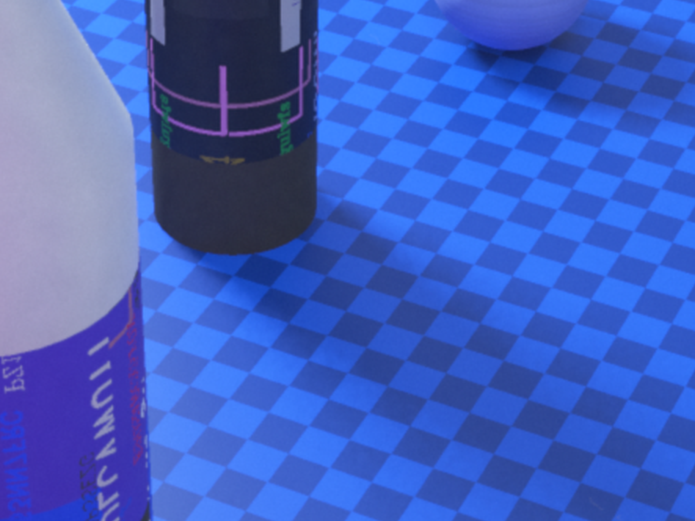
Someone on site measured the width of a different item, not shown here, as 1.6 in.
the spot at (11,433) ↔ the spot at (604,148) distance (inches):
14.7
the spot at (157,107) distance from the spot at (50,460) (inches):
9.9
